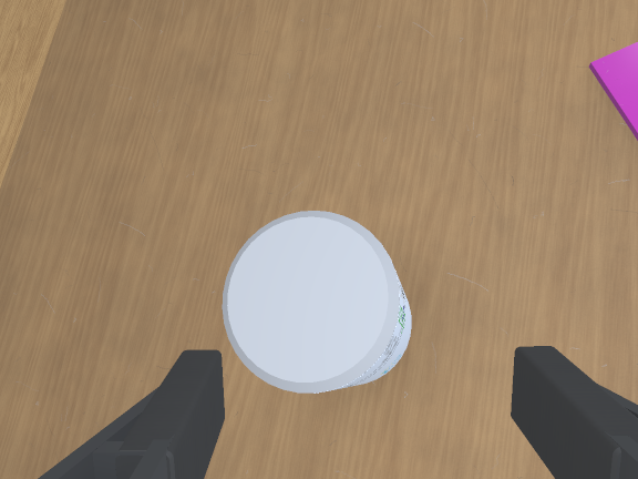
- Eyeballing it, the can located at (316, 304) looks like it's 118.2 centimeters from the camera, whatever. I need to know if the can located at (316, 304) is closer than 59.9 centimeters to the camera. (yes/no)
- Yes.
